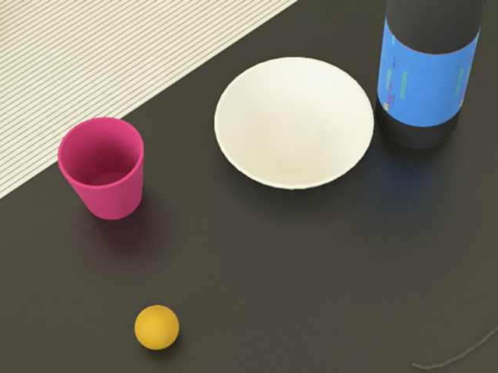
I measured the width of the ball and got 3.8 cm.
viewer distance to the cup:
98.9 cm
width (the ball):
3.8 cm
